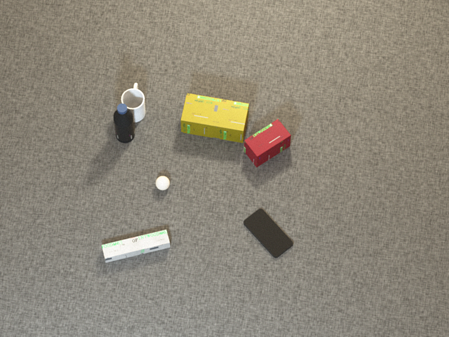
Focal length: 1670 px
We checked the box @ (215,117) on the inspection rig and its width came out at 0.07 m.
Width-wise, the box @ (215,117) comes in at 0.07 m.
